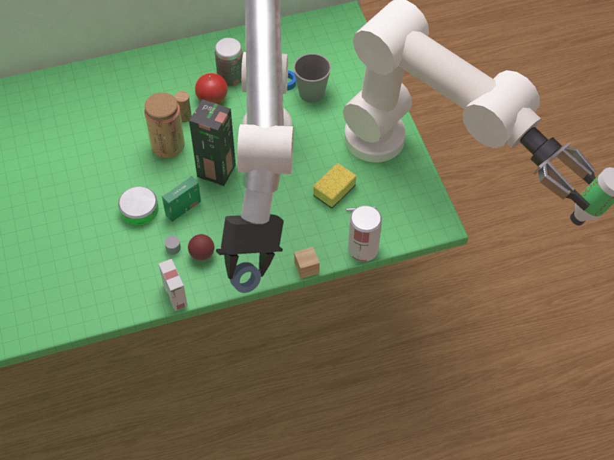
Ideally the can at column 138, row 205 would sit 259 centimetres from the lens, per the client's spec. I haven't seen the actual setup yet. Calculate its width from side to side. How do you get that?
Distance from the camera: about 220.9 cm
Endpoints: (119, 210), (157, 201)
Size in the image = sqrt((157 - 119)^2 + (210 - 201)^2) = 39 px
Focal length: about 1020 px
Actual size = distance from the camera * size in the image / focal length = 220.9 * 39 / 1020 = 8.4 cm
